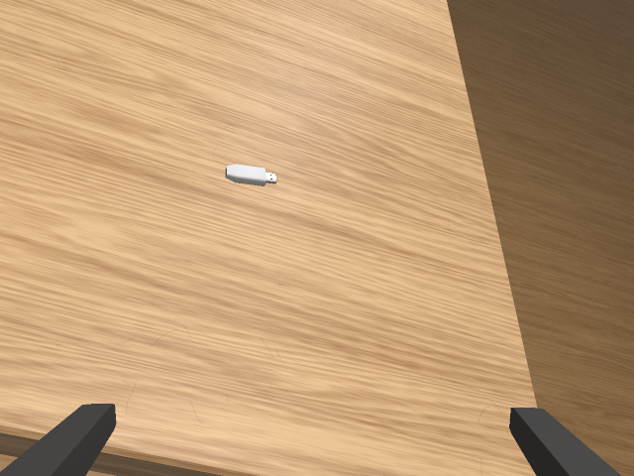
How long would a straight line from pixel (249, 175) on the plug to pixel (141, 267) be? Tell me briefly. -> Close to 0.09 m.
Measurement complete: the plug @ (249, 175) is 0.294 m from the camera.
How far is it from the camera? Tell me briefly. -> The answer is 0.294 m.
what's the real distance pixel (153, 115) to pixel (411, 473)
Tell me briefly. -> I get 0.239 m.
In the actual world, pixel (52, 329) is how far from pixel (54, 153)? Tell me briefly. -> I get 0.103 m.
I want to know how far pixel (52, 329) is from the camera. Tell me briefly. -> Depth: 0.207 m.
